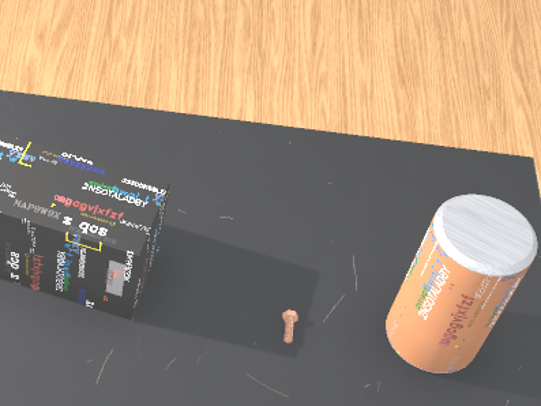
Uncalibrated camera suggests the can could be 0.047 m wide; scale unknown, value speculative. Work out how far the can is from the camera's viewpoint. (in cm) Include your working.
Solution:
Real size ≈ 6.4 cm
Opposite edges: (413, 261), (504, 306)
Apparent size = √((504 − 413)² + (306 − 261)²) = 102 px
Focal length ≈ 1130 px
Distance from the camera = focal length × real size ÷ apparent size = 1130 × 6.4 ÷ 102 = 70.9 cm
